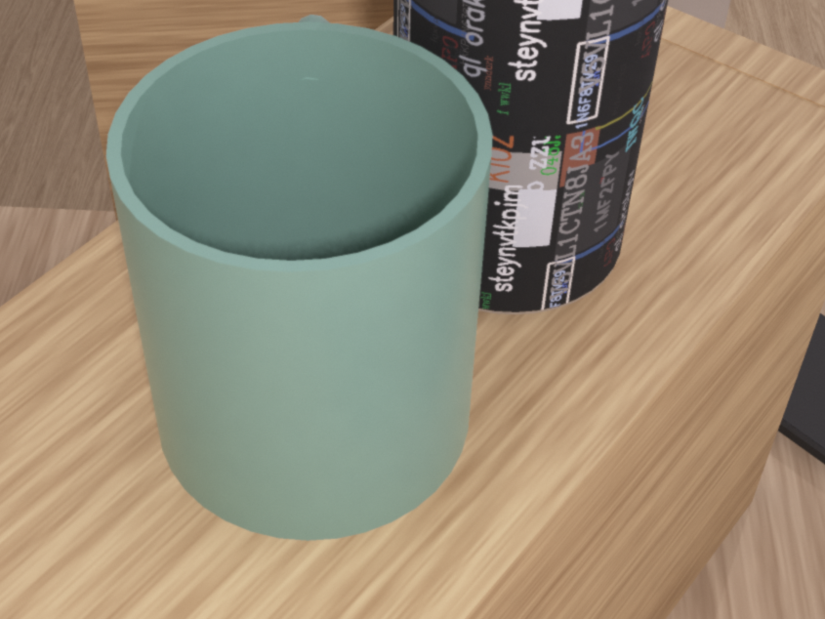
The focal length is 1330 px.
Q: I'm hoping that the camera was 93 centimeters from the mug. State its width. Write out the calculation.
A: Distance from the camera ≈ 28.4 cm
Edge pixels: (135, 312), (483, 246)
Span in pixels = √((483 − 135)² + (312 − 246)²) = 354 px
Actual span = distance from the camera × span in pixels / focal length = 28.4 × 354 / 1330 = 7.6 cm
